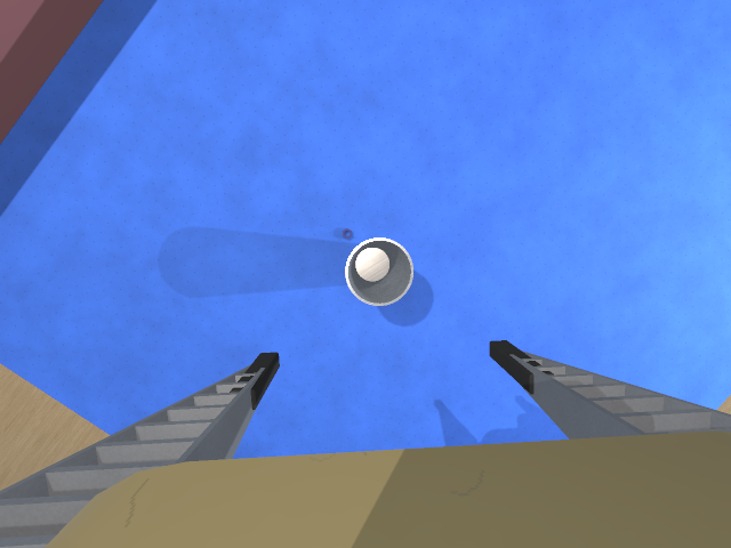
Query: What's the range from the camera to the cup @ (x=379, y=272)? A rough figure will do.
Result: 50 cm.
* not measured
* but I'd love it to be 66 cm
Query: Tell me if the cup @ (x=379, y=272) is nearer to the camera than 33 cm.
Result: No.
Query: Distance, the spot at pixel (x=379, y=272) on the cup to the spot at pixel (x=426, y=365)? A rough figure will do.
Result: 16 cm.
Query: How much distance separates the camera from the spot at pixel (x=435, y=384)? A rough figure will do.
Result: 52 cm.
